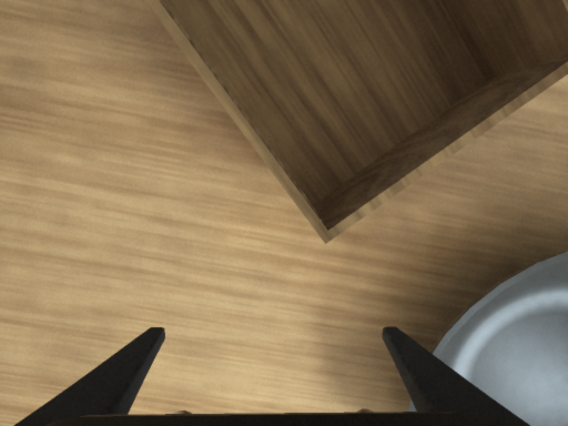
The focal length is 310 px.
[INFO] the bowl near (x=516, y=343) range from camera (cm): 15.9
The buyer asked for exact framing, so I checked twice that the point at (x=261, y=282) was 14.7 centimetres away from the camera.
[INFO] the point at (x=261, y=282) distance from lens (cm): 14.7
